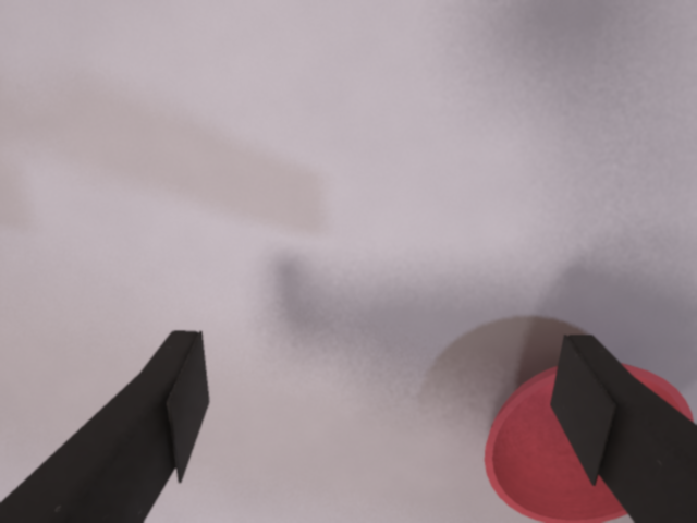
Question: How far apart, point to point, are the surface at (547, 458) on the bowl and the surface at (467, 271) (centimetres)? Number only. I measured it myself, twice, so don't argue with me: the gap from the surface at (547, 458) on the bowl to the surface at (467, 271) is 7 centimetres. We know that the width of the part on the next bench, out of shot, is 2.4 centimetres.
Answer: 7

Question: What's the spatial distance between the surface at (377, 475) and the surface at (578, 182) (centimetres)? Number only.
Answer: 11.2

